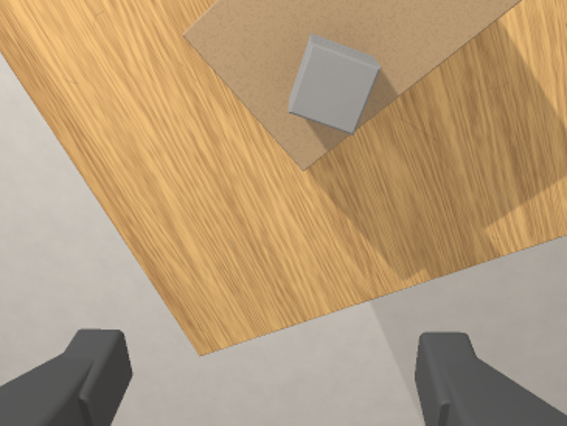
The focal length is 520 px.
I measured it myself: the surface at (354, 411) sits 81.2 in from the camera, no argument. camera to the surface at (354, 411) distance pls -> You said it's 81.2 in.
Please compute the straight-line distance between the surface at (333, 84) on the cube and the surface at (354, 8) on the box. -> It comes to 2.4 in.
